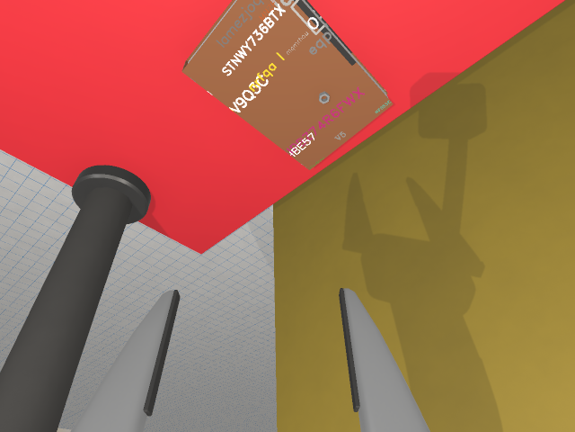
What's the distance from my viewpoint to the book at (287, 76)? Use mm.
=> I'd estimate 340 mm.
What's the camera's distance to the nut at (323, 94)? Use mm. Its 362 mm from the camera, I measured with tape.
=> You said it's 362 mm.
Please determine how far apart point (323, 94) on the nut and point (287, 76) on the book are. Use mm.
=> I get 41 mm.
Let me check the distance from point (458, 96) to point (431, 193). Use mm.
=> It comes to 203 mm.
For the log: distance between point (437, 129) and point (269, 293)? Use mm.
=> It comes to 1595 mm.
